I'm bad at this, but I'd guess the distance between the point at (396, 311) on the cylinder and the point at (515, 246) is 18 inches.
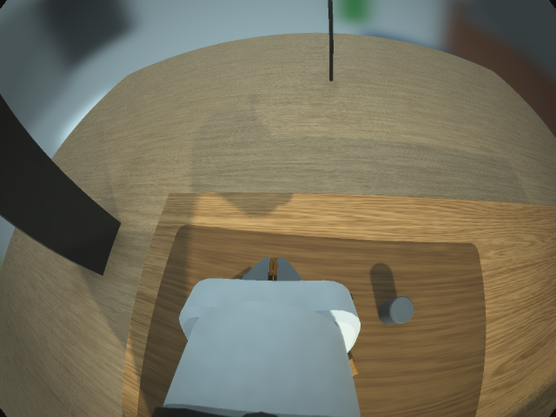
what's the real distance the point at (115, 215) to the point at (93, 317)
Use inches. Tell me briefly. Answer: It comes to 28.4 inches.
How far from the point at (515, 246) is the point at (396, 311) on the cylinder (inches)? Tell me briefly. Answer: Around 12.5 inches.
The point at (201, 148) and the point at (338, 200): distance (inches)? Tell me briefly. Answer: 52.4 inches
